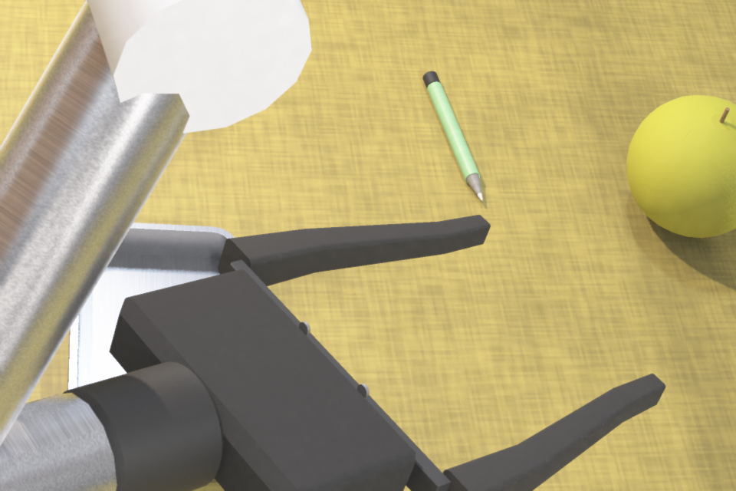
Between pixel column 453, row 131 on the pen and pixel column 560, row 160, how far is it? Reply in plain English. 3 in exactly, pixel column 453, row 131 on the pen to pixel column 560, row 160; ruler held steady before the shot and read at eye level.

3 in, going by the figure you gave.

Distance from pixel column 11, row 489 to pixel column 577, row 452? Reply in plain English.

Straight line: 9 in.

